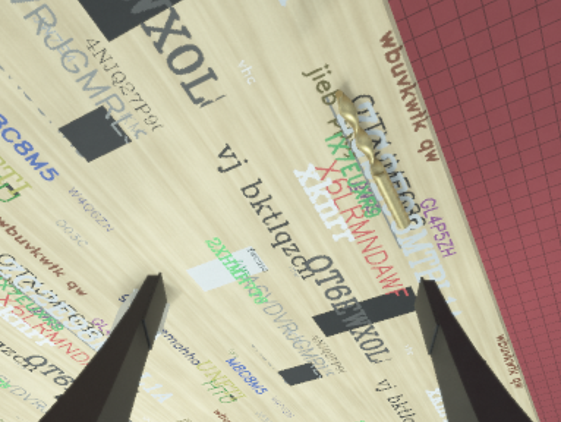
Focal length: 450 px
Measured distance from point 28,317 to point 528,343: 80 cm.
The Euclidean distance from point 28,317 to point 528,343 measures 80 cm.
